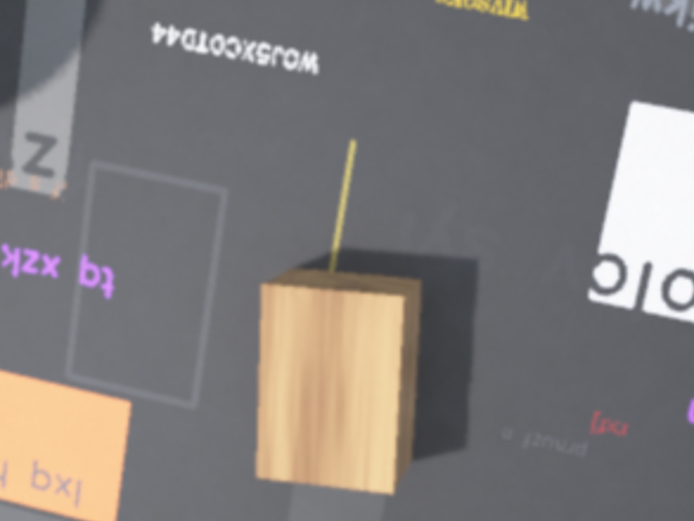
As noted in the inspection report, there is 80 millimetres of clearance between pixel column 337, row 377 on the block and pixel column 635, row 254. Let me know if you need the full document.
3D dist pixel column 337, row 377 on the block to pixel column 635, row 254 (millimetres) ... 80
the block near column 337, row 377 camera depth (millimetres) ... 277
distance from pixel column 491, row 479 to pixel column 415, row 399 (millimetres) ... 29
